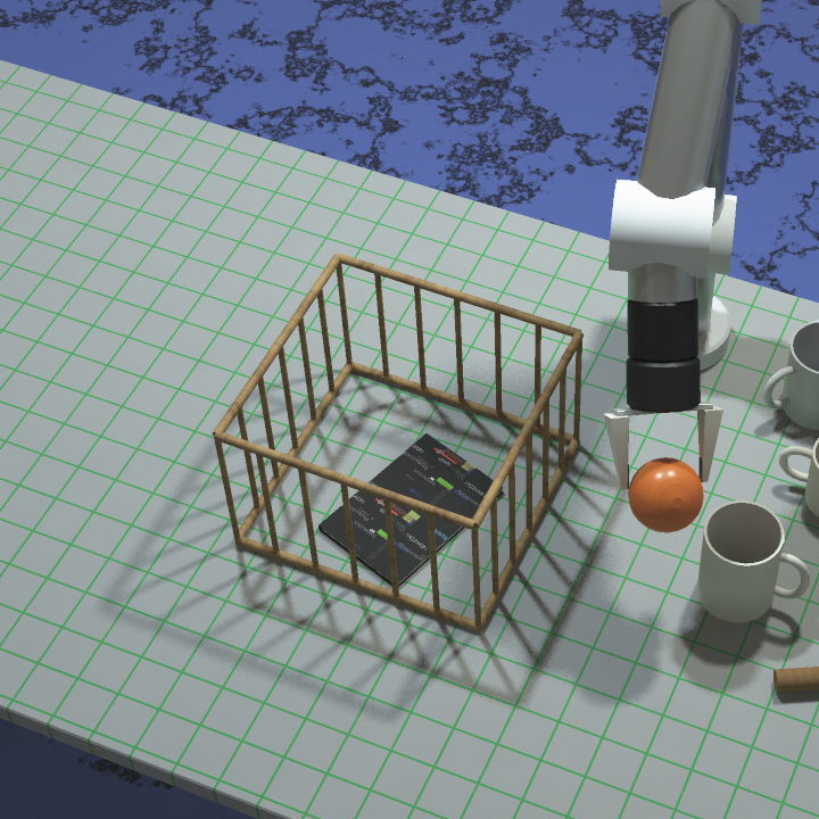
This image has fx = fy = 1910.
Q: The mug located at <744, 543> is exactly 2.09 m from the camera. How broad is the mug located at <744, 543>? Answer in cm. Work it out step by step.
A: Depth ≈ 209.0 cm (your figure)
Endpoints: (697, 583), (783, 539)
Apparent span = √((783 − 697)² + (583 − 539)²) = 97 px
Physical span = depth × apparent span ÷ focal length = 209.0 × 97 ÷ 1910 = 10.6 cm
